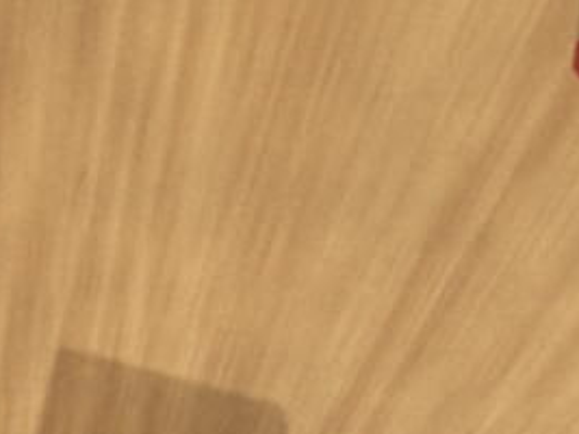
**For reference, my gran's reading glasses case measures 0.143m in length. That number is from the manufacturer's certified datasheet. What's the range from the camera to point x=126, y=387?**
0.229m

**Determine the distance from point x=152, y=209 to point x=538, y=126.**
0.092m

